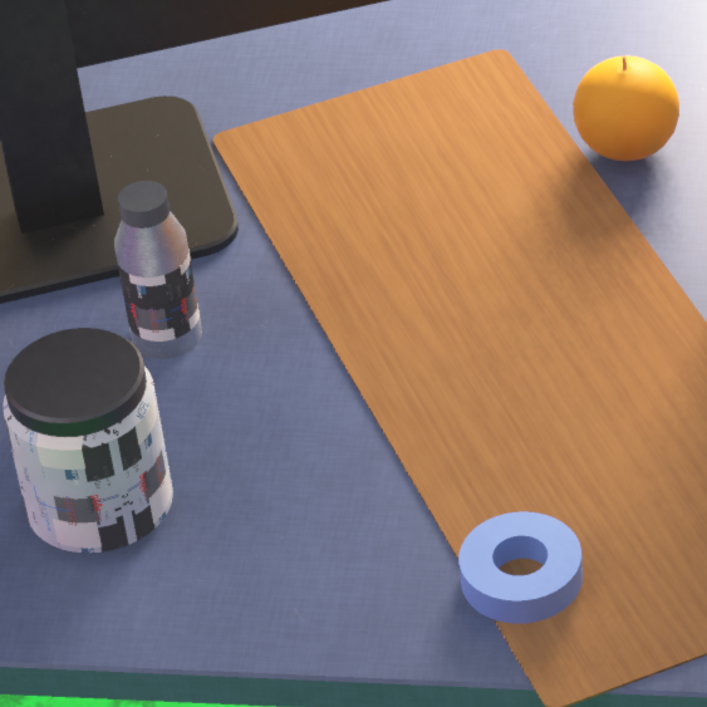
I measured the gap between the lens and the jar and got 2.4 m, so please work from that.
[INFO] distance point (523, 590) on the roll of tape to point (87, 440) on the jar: 0.36 m
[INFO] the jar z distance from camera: 2.4 m
